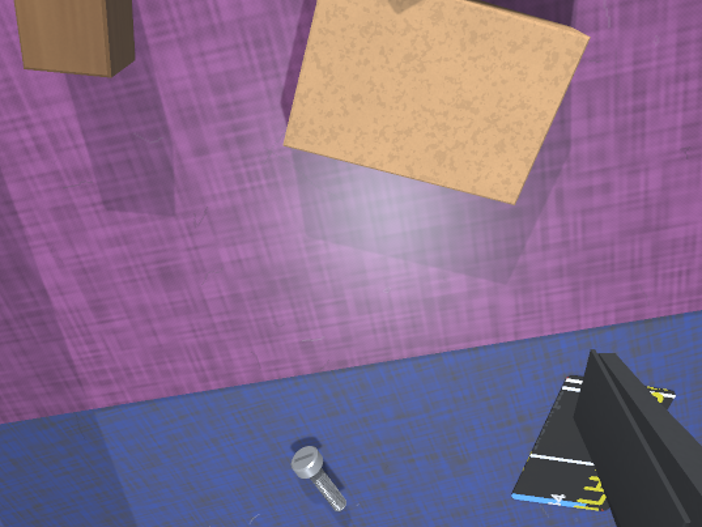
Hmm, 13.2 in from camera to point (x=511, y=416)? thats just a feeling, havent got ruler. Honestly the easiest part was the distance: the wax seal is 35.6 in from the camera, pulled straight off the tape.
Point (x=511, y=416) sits 12 in from the camera.
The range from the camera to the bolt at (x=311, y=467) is 11.9 in.
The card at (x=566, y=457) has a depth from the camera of 12.5 in.
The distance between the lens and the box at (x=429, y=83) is 7.9 in.
